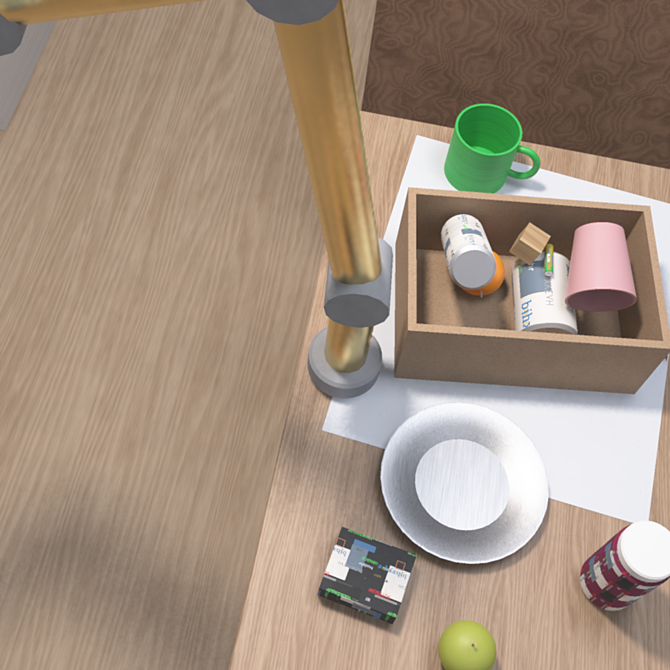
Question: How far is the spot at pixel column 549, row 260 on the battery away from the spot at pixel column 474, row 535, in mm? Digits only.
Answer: 344

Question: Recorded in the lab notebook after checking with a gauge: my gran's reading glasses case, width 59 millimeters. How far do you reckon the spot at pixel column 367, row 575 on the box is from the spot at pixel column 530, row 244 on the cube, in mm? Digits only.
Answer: 437

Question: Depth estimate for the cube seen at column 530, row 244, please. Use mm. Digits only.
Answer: 1118

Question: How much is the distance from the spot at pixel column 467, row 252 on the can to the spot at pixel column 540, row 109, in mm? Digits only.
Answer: 772

